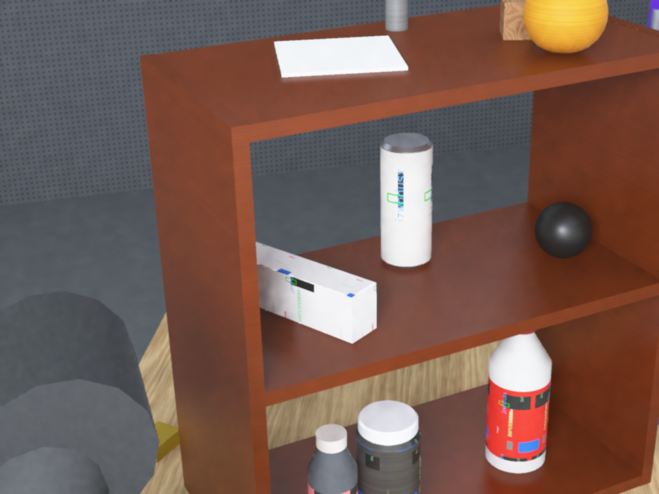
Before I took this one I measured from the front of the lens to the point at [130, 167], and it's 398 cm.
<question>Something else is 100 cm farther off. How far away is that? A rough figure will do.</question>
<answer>498 cm</answer>
